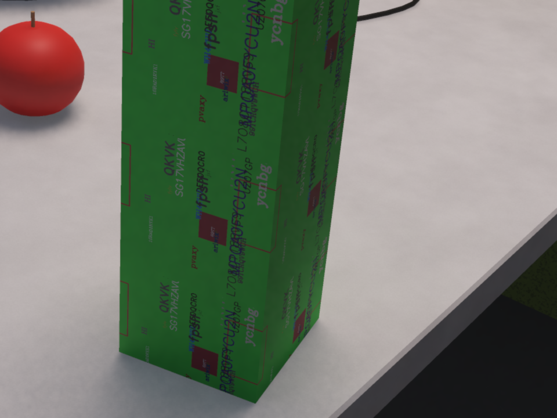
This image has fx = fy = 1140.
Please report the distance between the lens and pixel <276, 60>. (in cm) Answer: About 43.6 centimetres.
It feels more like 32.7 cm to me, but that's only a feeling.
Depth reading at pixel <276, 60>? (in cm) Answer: About 43.6 centimetres.
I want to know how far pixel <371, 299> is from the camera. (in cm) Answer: About 60.4 centimetres.
